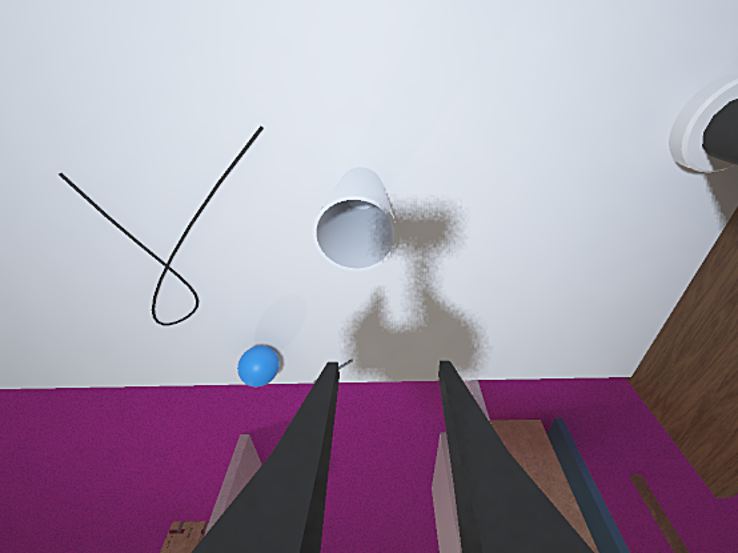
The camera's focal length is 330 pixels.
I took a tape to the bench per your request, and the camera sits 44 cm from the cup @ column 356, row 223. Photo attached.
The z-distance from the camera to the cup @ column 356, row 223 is 44 cm.
